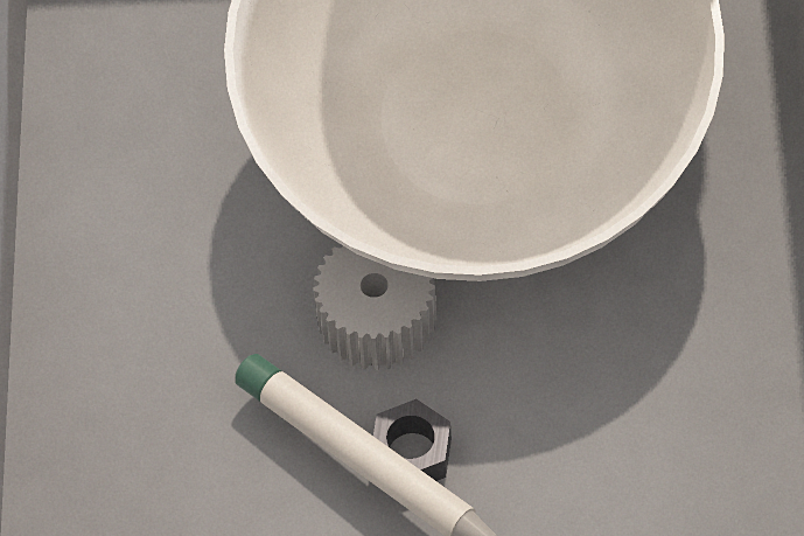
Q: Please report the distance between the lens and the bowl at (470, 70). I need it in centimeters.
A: It's 109.6 centimetres away.
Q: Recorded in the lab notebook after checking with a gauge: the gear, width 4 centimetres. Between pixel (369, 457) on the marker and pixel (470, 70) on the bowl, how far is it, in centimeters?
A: Straight line: 14.7 centimetres.
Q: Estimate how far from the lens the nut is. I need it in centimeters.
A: 95.1 centimetres from the camera.
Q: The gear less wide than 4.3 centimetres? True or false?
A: True
